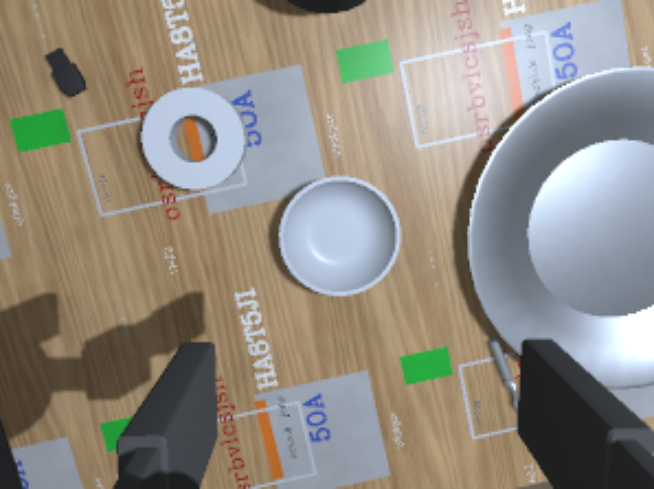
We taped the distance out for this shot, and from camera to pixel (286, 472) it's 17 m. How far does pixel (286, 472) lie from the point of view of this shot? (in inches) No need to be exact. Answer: I think there's been a mix-up: it looks like 17 inches, not 17 m.
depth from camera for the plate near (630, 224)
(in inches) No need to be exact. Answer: ~16 inches
